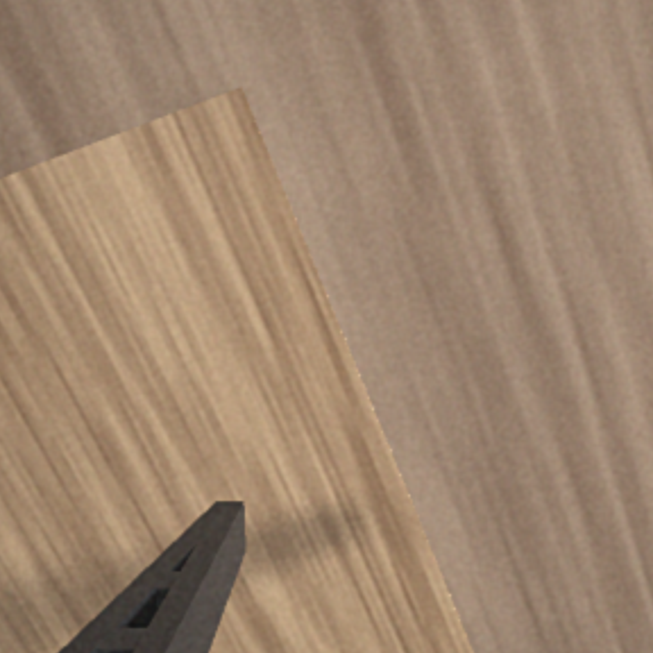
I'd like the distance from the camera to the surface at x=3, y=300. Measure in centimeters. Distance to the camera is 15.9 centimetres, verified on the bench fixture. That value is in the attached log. 15.9 centimetres
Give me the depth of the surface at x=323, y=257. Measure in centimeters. 14.5 centimetres
